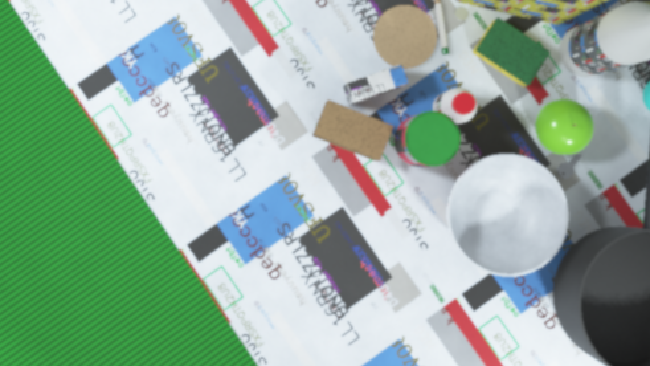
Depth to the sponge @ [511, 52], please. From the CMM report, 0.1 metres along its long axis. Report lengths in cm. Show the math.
True size = 10.0 cm, as given
Edge pixels: (485, 34), (538, 70)
Apparent size = sqrt((538 - 485)^2 + (70 - 34)^2) = 64 px
Focal length: about 900 px
Depth = focal length * true size / apparent size = 900 * 10.0 / 64 = 140.6 cm
